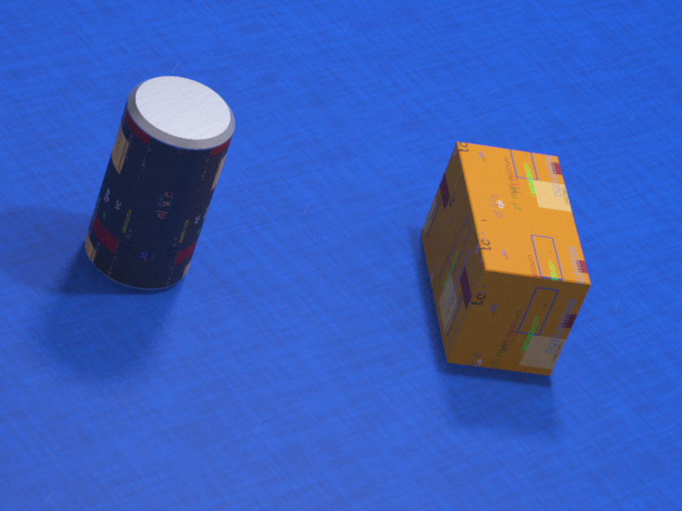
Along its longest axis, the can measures 0.13 meters.
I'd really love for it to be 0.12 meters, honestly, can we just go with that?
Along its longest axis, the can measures 0.13 meters.
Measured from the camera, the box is 1.83 meters away.
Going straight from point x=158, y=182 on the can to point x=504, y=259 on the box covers 0.22 meters.
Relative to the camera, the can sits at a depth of 1.78 meters.
